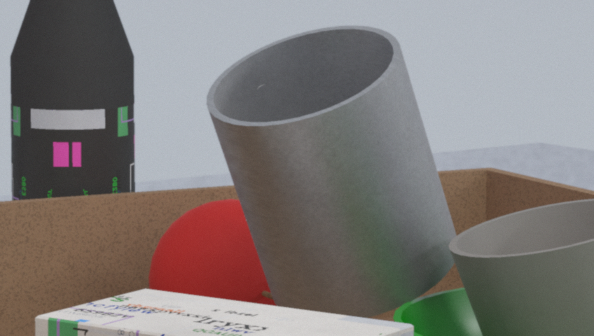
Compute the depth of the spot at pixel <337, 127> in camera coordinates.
That's 36.5 inches.
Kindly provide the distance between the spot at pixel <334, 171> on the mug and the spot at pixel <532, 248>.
My estimate is 3.9 inches.
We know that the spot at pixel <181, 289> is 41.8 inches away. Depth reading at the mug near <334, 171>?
The depth is 36.8 inches.
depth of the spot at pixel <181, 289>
No need to estimate: it's 41.8 inches.
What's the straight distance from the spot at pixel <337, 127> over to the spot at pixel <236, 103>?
I get 2.9 inches.
